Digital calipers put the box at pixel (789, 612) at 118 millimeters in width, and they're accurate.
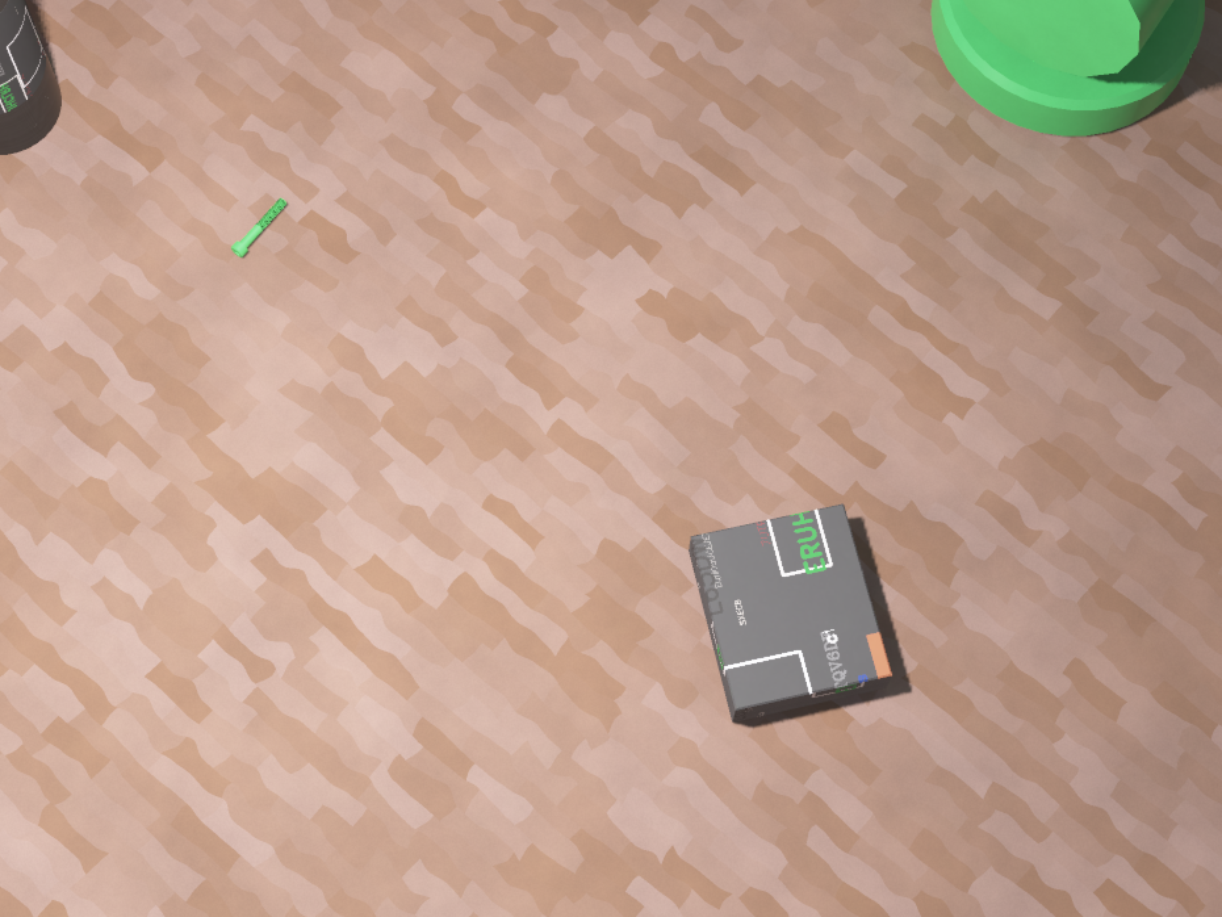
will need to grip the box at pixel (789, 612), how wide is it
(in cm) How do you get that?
Real size = 11.8 cm (your figure)
So the width is 11.8 cm.
